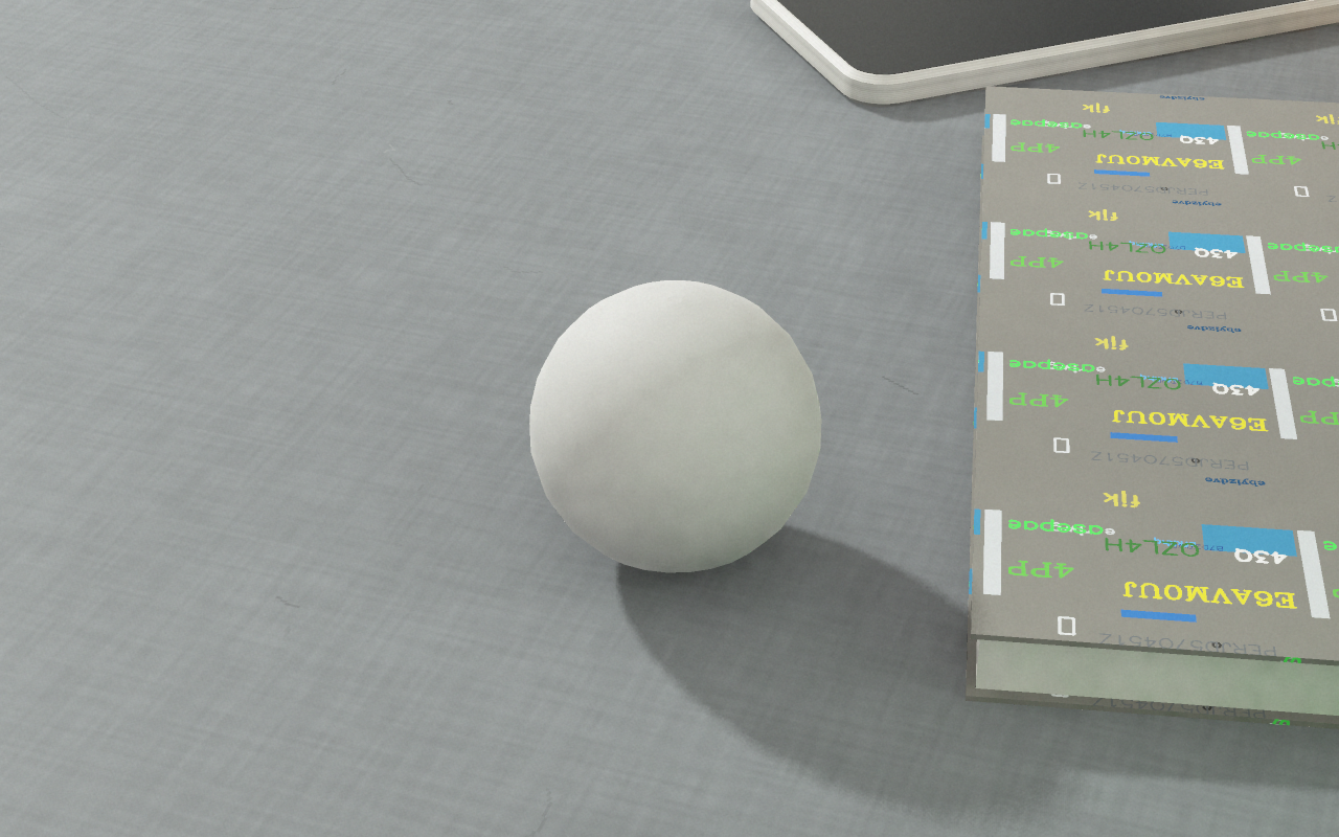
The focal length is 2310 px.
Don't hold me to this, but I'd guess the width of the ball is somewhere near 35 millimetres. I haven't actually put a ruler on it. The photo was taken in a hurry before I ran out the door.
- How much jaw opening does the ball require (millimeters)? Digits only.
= 47
